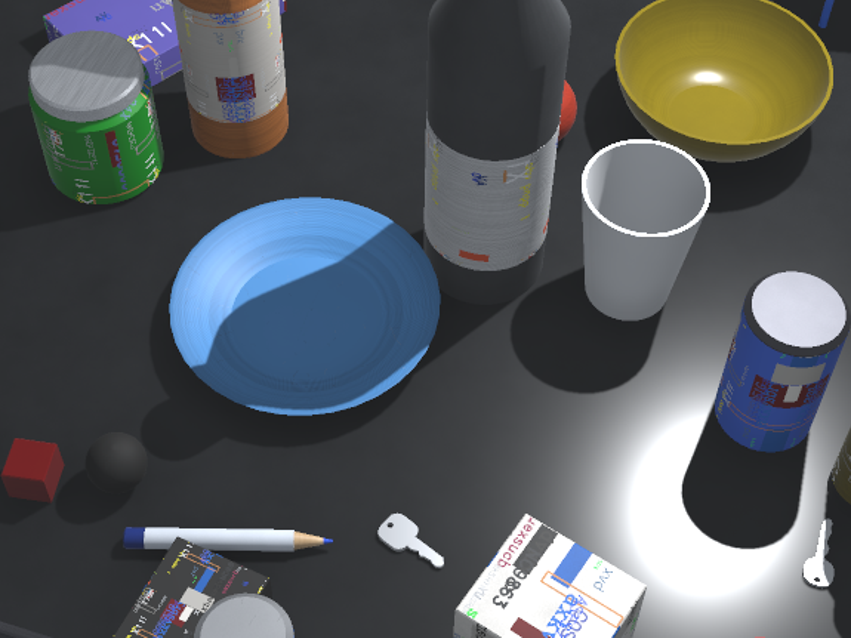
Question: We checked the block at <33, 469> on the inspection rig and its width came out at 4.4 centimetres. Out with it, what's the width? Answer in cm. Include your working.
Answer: Actual size ≈ 4.4 cm (your figure)
There's nothing to calculate: the width is 4.4 cm.
